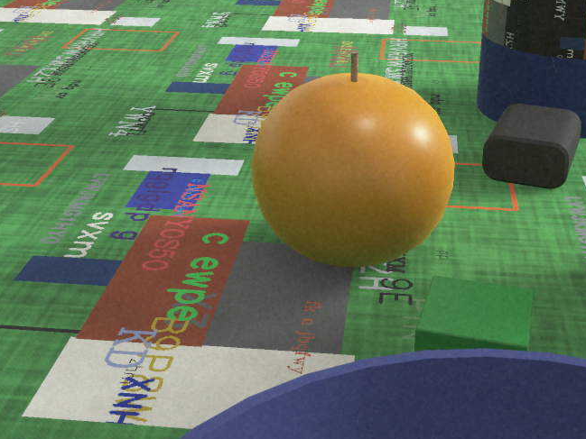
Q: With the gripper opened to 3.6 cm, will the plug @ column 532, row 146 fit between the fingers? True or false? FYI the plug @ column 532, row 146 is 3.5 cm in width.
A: True.
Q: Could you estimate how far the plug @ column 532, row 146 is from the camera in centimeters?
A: 36.7
